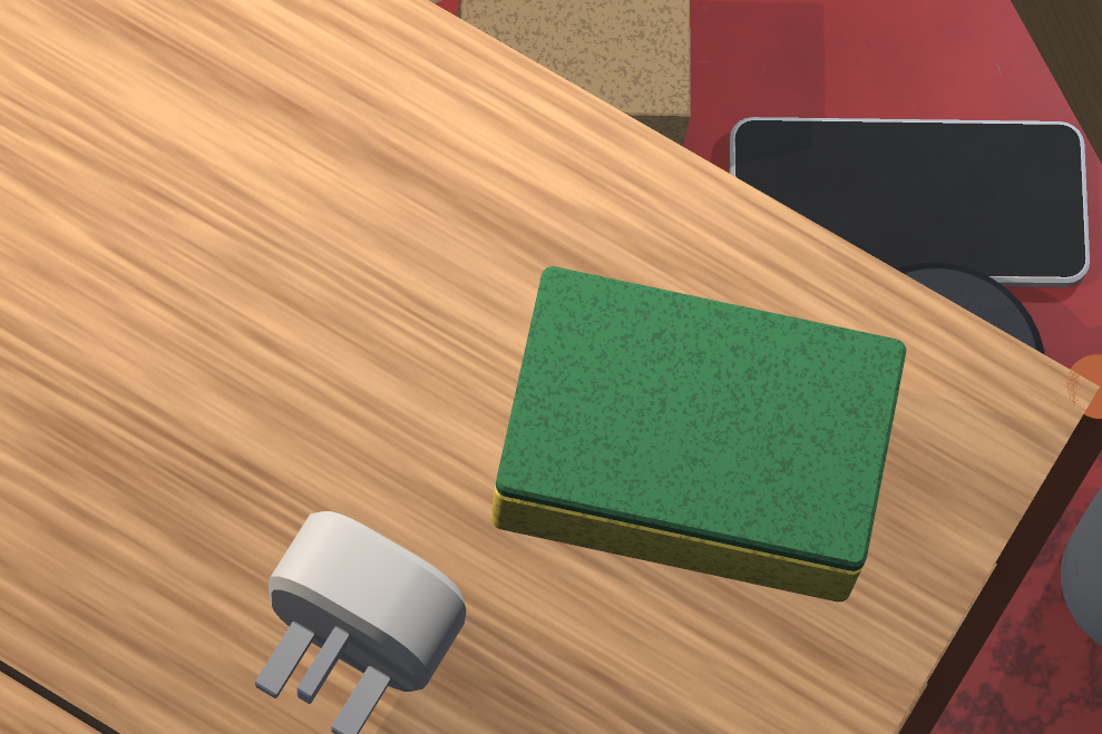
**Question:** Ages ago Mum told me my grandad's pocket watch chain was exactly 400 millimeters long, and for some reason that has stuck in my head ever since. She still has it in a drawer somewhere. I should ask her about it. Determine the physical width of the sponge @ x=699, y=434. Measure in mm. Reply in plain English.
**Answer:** I'd estimate 92 millimeters.

